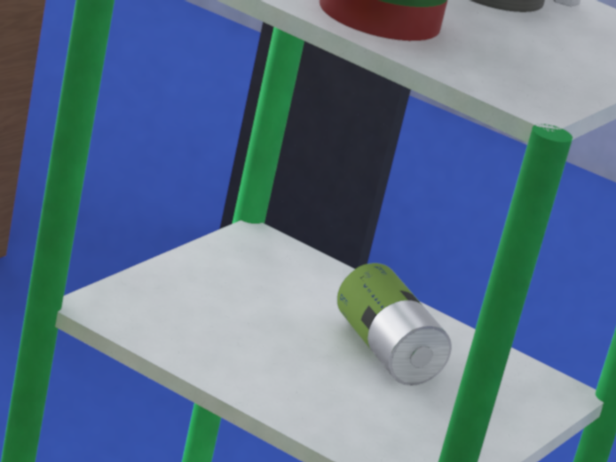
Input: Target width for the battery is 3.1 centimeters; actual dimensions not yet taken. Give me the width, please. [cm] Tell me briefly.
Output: Around 3.2 centimeters, I'd say.
